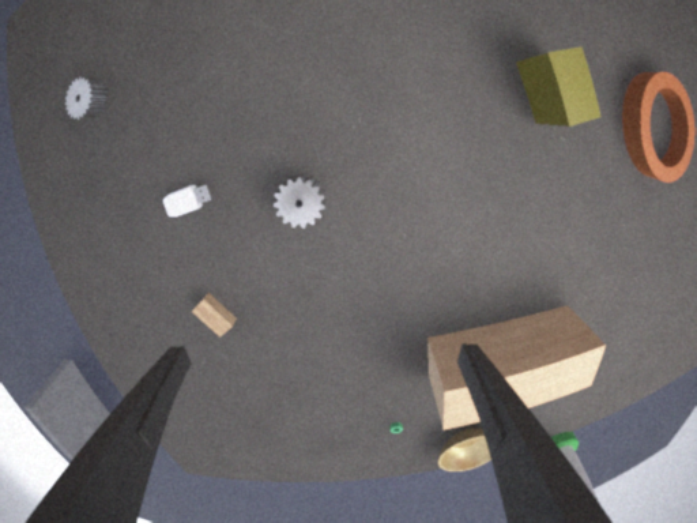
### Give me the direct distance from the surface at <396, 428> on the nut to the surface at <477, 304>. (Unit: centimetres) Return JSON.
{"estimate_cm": 18}

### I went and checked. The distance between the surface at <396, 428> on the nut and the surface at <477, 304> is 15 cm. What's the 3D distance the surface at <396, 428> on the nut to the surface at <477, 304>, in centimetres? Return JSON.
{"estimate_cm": 15}

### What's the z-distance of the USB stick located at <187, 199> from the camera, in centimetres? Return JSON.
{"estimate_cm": 18}

